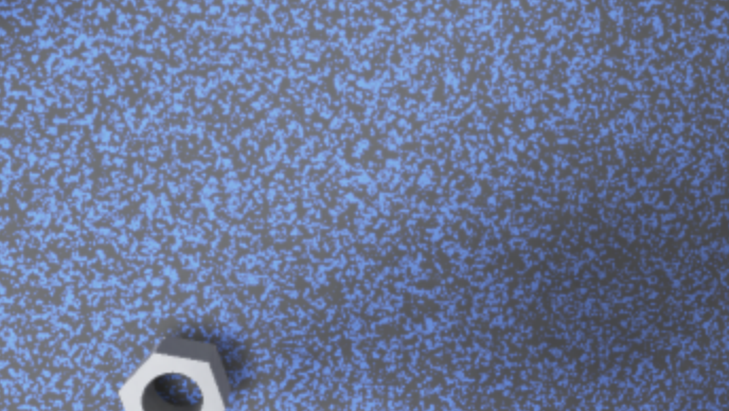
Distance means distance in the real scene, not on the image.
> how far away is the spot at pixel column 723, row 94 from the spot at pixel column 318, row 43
9.3 centimeters.
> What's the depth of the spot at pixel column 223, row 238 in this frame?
14.3 centimeters.
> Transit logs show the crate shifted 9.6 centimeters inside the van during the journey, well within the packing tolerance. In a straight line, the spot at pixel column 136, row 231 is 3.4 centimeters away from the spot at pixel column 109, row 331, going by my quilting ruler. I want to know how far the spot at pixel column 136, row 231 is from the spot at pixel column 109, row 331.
3.4 centimeters.
